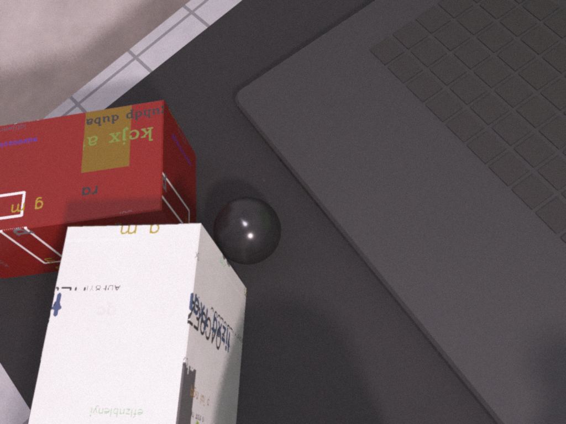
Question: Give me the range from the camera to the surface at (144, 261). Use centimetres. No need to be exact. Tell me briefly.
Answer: Its depth is about 31cm.

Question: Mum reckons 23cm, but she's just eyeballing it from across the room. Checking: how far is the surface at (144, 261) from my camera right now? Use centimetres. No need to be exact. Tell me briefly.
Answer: Approximately 31cm.

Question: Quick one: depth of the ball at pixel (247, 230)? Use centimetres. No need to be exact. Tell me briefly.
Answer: About 37cm.

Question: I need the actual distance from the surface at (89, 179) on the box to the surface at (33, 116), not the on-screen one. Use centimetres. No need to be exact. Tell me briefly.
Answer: 45cm

